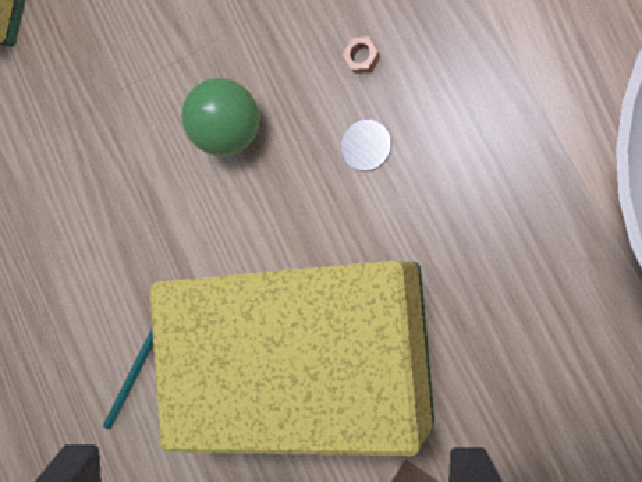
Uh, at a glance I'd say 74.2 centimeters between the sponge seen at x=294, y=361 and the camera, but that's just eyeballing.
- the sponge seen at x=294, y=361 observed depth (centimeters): 21.4
